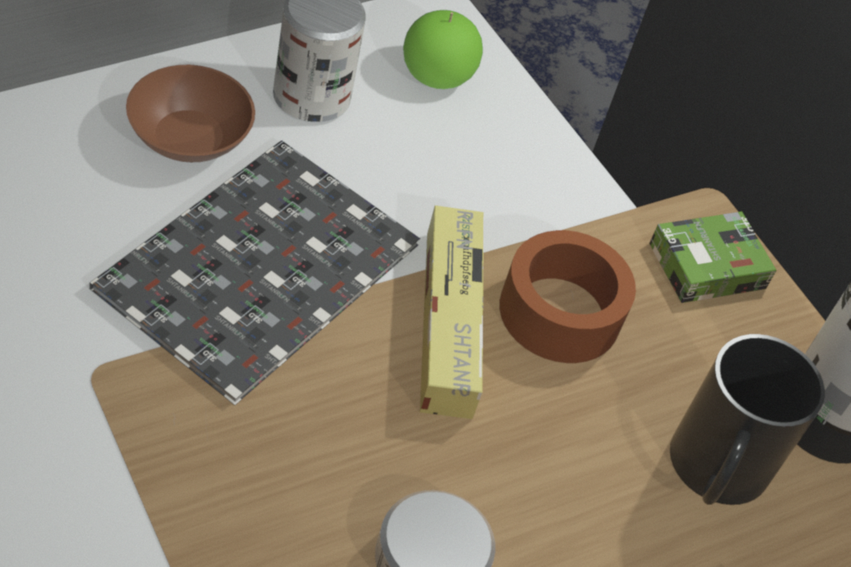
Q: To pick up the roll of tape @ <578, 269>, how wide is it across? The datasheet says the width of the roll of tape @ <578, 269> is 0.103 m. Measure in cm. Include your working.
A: Physical span = 10.3 cm (as stated)
So the width is 10.3 cm.
